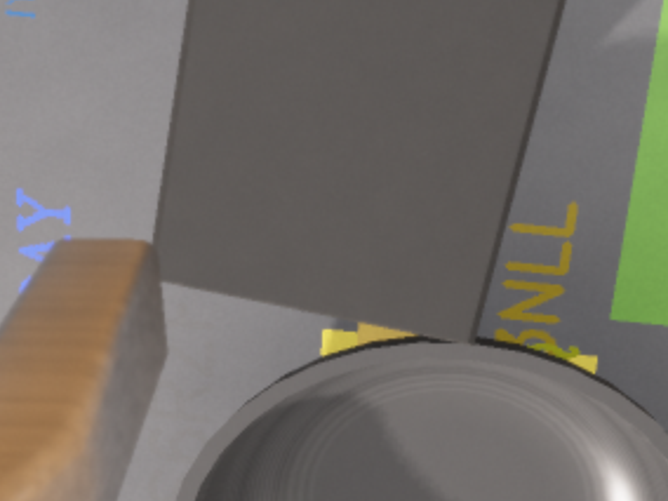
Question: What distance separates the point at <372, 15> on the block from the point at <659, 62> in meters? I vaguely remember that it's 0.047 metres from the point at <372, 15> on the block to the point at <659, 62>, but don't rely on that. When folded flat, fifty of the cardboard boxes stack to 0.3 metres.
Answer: 0.076

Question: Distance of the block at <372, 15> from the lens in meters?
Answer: 0.179

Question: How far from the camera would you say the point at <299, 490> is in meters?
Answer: 0.279

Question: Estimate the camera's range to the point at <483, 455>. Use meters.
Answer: 0.273

